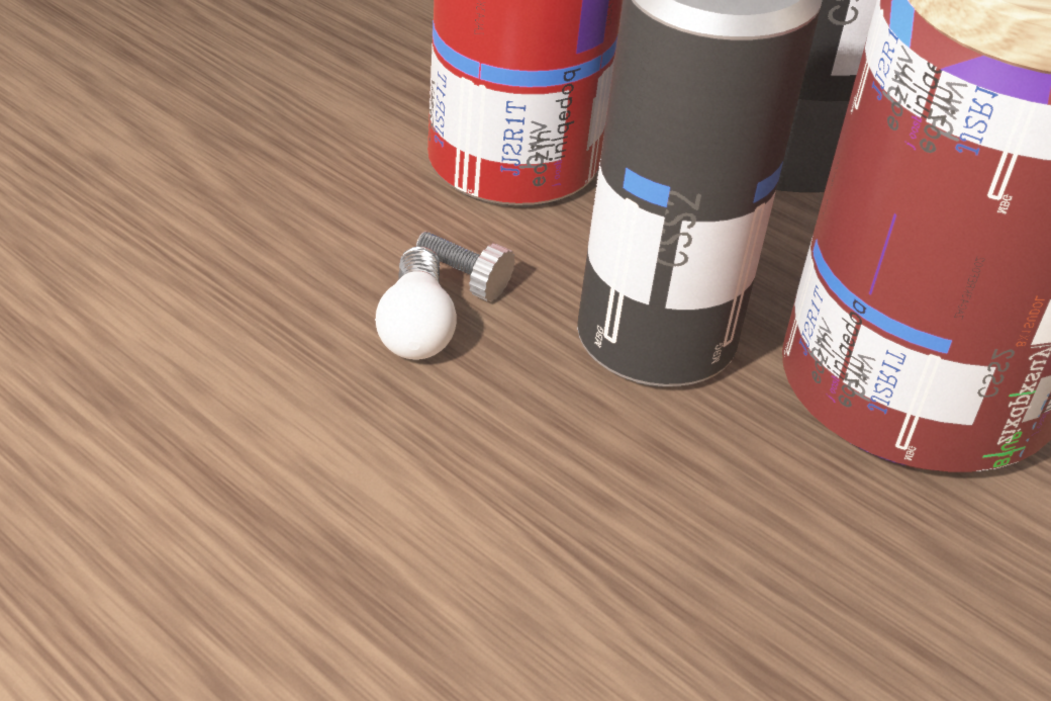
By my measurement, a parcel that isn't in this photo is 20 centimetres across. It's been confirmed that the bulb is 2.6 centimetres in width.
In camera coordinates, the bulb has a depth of 51.4 centimetres.
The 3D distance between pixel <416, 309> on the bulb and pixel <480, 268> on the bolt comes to 4.3 centimetres.
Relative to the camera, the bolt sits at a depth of 54.5 centimetres.
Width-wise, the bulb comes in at 2.6 centimetres.
